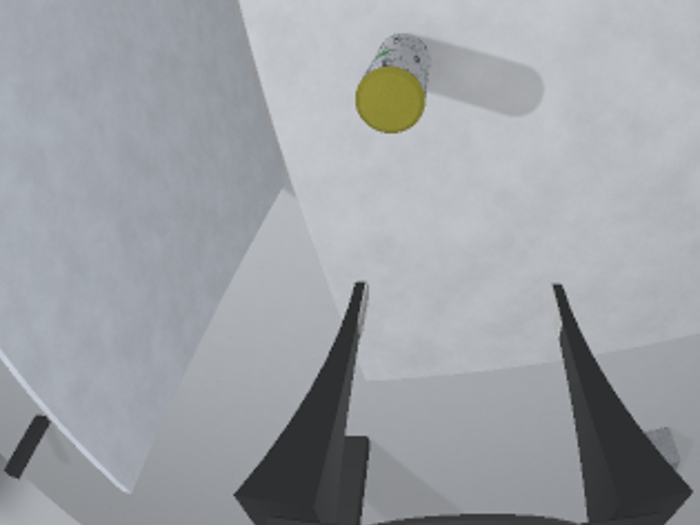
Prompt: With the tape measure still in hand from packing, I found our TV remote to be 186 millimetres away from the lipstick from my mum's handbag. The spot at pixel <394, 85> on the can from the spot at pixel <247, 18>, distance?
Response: They're about 214 millimetres apart.

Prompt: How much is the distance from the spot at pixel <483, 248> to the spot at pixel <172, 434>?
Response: That's roughly 2483 millimetres.

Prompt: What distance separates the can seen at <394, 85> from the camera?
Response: It's about 340 millimetres away.

